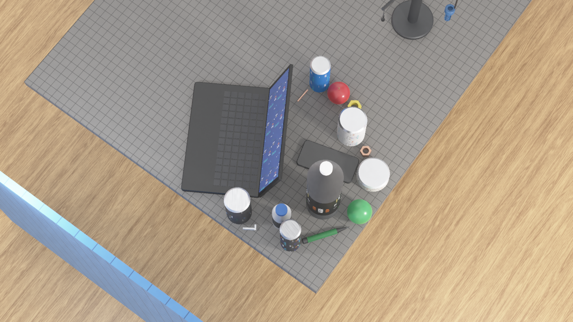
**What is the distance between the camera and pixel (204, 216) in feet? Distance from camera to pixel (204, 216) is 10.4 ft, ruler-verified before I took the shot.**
10.4

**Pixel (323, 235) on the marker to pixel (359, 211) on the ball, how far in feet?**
0.3

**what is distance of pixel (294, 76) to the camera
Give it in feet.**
8.8

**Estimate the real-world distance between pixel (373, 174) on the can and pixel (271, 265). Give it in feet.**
2.2

